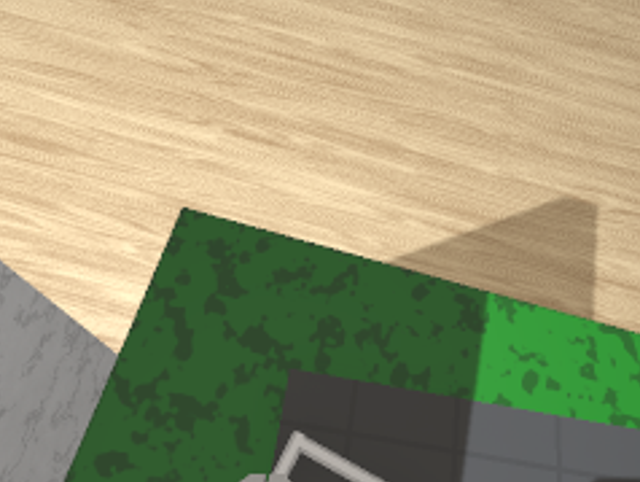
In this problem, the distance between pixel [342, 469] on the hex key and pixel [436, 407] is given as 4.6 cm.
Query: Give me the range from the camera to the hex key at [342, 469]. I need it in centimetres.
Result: ~19.8 cm.
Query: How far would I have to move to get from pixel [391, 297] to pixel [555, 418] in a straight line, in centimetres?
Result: ~8.3 cm.
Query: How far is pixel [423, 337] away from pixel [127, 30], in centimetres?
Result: ~117.7 cm.
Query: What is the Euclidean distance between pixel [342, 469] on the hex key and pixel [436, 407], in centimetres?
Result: 4.6 cm.
